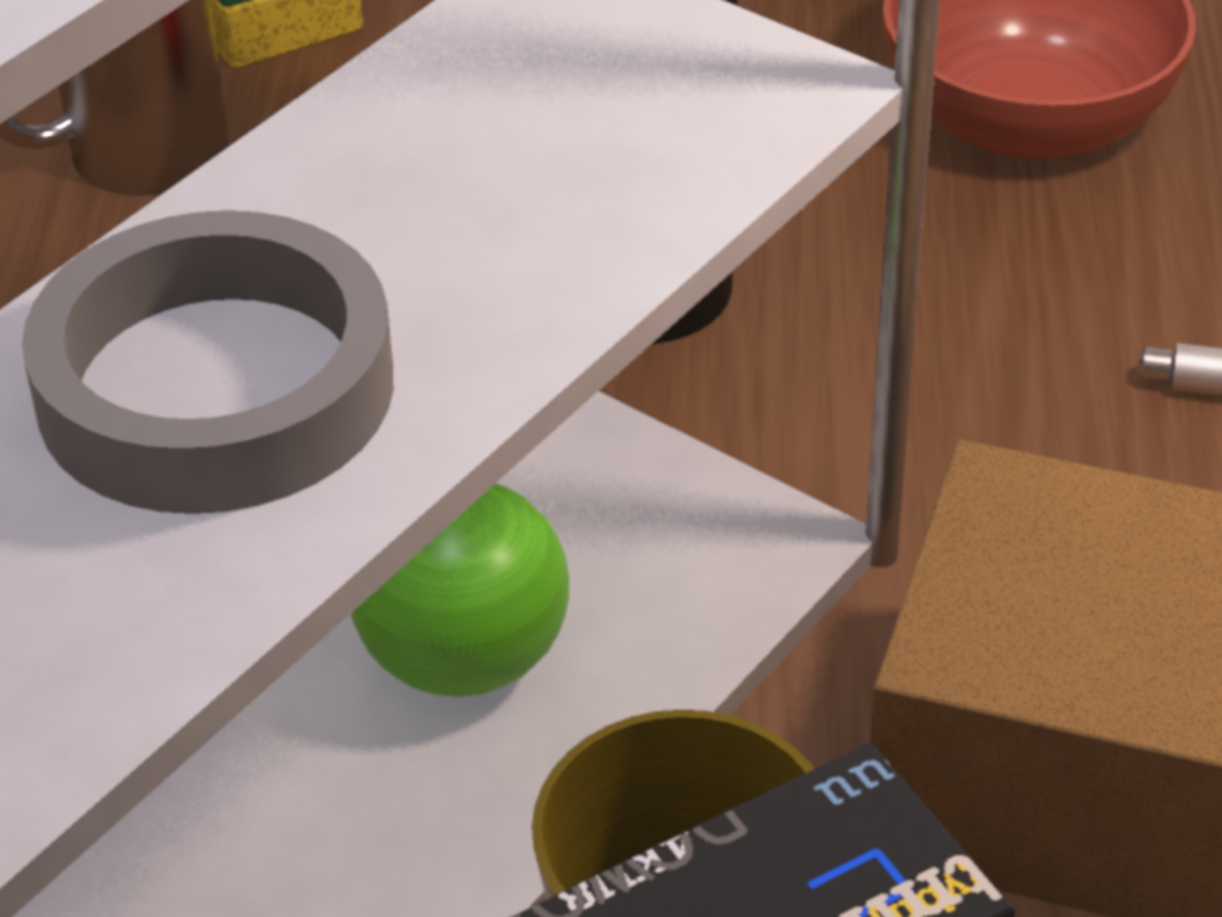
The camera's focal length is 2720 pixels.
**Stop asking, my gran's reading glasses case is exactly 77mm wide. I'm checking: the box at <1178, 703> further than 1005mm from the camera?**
No

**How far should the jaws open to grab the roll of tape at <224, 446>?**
95mm

